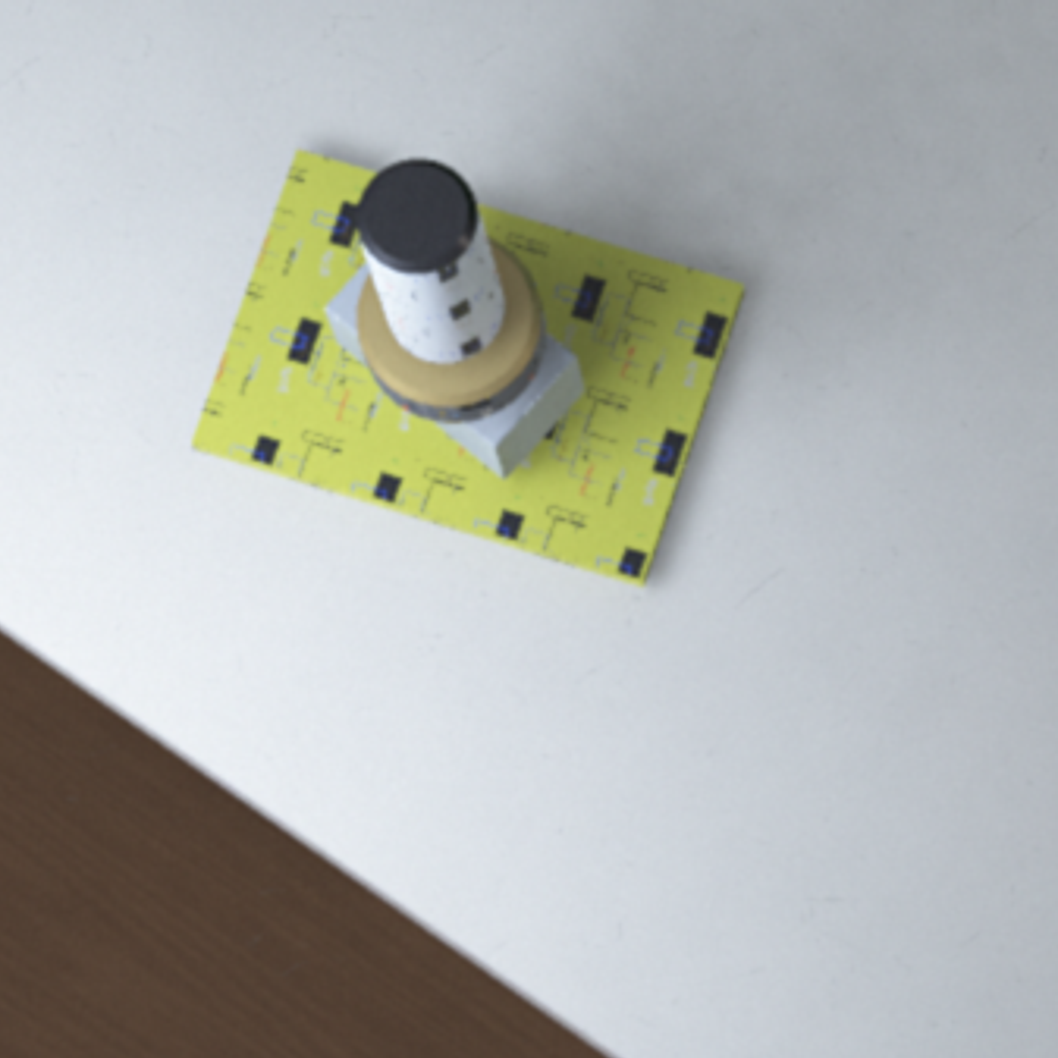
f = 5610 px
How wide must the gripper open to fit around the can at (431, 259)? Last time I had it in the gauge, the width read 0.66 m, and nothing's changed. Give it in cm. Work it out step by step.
0.66 m can't be right, so I'll go by the picture.
Distance from the camera ~ 243.8 cm
Endpoints: (374, 279), (487, 241)
Apparent size = sqrt((487 - 374)**2 + (279 - 241)**2) = 119 px
Physical size = distance from the camera * apparent size / focal length = 243.8 * 119 / 5610 = 5.2 cm
